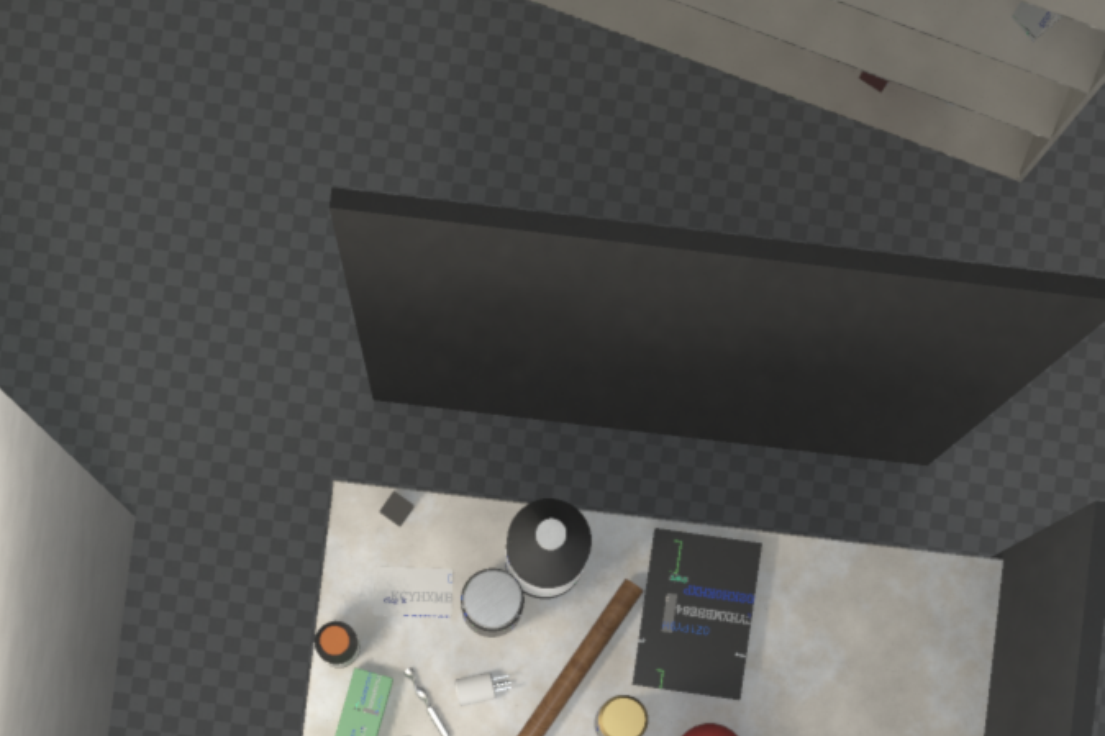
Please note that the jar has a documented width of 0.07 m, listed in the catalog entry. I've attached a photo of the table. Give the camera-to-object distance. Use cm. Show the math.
Physical span: about 7.0 cm, as given
Endpoints: (461, 603), (523, 603)
Apparent span = 523 - 461 = 62 px
Focal length: about 3350 px
Distance = focal length * physical span / apparent span = 3350 * 7.0 / 62 = 378.2 cm
